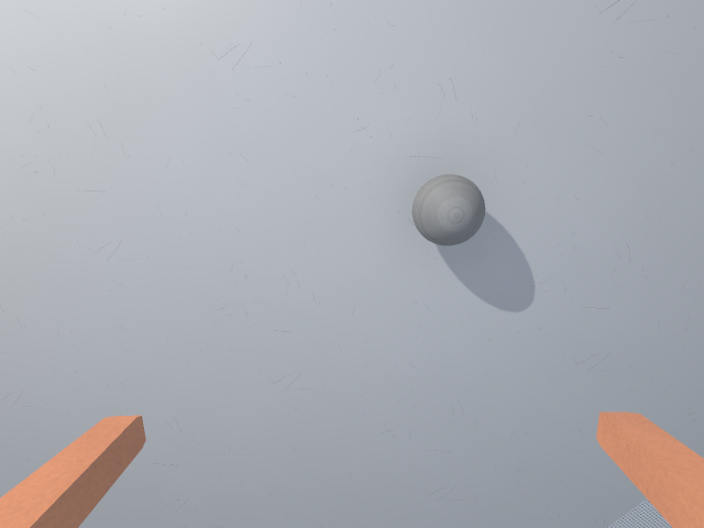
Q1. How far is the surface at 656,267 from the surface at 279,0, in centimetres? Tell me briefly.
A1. Looks like 29.6 cm.

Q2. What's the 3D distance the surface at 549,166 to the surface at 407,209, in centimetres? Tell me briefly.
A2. approx 9.3 cm

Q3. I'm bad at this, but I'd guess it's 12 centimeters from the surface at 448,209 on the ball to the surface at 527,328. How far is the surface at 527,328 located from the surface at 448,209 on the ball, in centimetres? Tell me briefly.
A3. Roughly 12.2 cm.

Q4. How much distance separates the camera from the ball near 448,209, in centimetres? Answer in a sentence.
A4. The depth is 20.3 cm.

